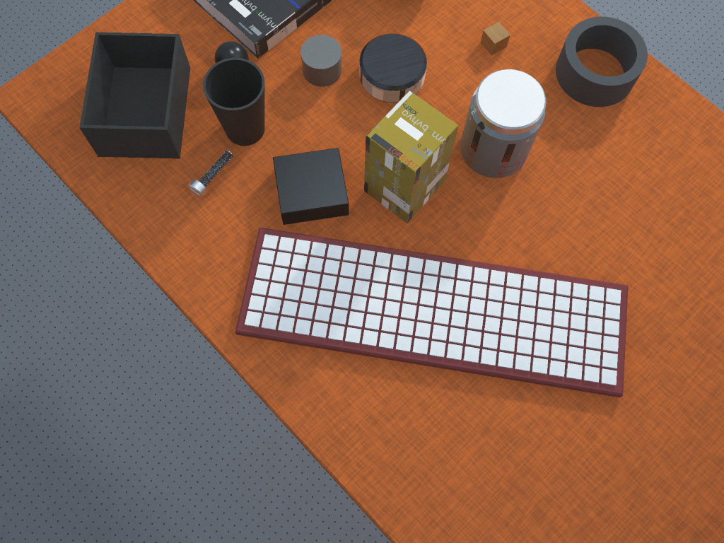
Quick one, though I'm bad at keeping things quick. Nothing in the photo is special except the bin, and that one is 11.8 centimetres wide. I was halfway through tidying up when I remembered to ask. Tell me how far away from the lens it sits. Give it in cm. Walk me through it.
True size ~ 11.8 cm (as stated)
Endpoints: (85, 89), (186, 100)
Size in pixels = sqrt((186 - 85)**2 + (100 - 89)**2) = 102 px
Focal length ~ 760 px
Distance = focal length * true size / size in pixels = 760 * 11.8 / 102 = 87.9 cm
